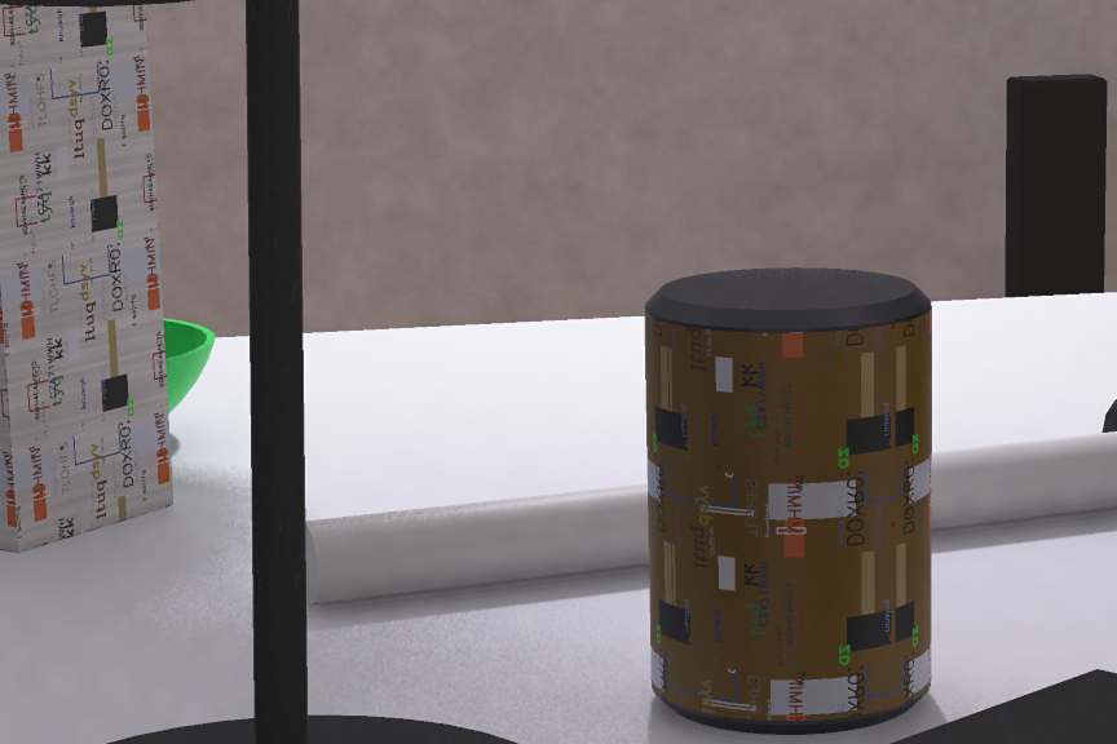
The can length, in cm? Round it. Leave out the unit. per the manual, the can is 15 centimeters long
15
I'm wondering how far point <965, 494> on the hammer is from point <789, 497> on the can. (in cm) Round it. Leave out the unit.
27
